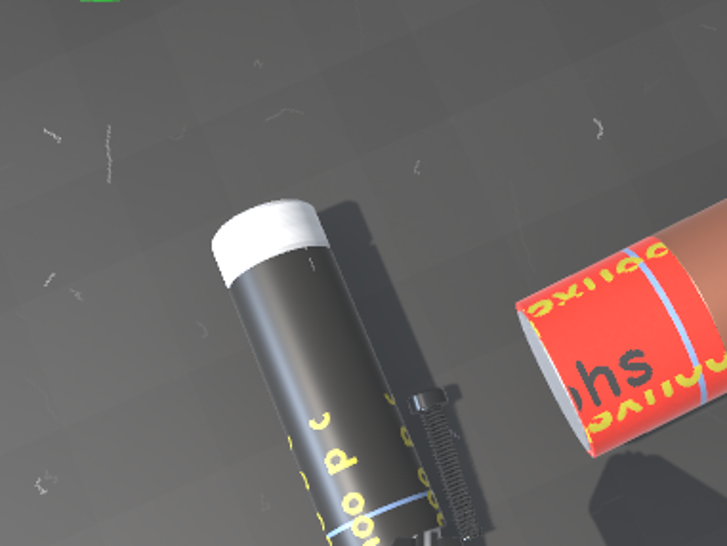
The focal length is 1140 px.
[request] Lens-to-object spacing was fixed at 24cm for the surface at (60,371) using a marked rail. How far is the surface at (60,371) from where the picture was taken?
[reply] 24cm
